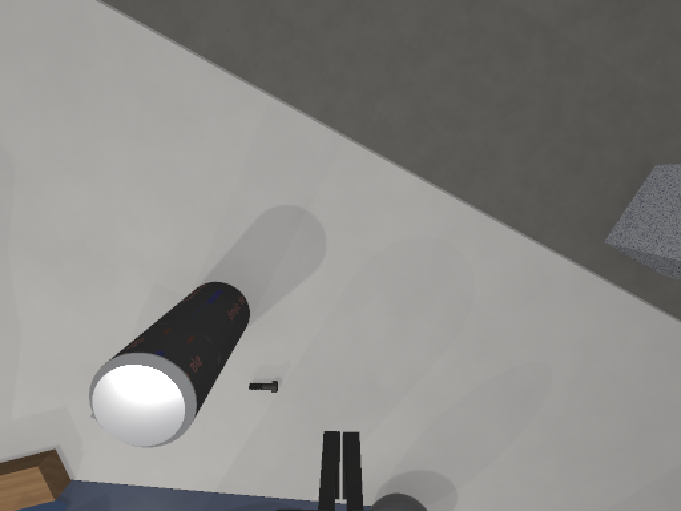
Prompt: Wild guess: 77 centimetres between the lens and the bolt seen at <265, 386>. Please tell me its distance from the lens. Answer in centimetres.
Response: 32.3 cm

